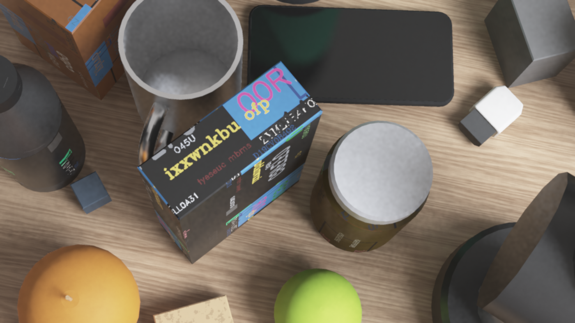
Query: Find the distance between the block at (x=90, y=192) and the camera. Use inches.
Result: 24.1 in
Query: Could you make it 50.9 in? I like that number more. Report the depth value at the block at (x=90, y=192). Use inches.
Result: 24.1 in
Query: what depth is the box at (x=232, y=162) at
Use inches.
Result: 18.4 in
